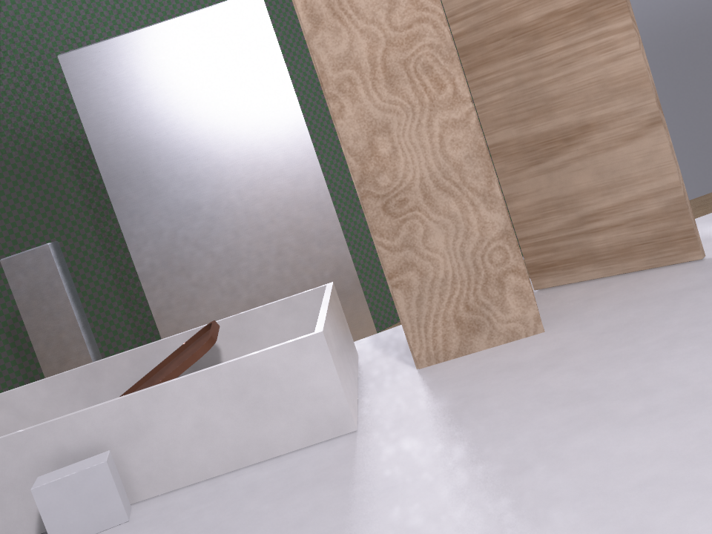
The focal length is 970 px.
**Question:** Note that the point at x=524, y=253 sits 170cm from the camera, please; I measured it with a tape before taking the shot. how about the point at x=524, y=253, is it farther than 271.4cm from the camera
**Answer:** no

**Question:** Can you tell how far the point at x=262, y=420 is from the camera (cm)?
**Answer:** 123.1cm

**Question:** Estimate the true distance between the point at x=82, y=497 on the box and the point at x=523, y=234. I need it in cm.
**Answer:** 87.6cm

